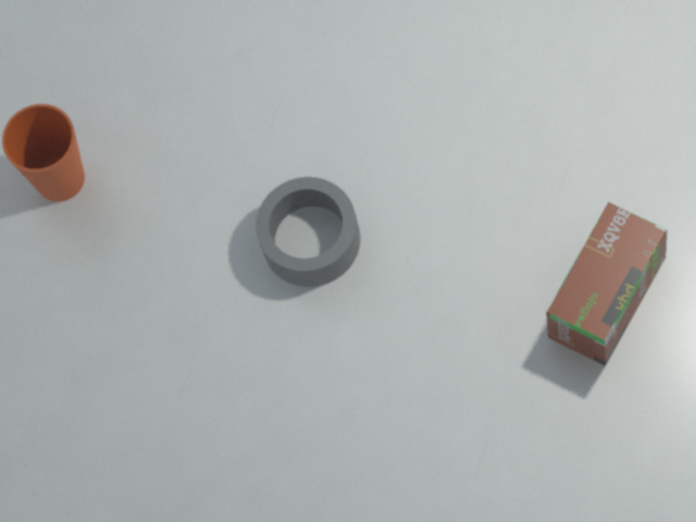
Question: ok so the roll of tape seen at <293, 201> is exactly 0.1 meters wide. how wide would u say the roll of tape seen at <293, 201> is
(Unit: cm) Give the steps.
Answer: Actual size = 10.0 cm (from the question)
There's nothing to calculate: the width is 10.0 cm.
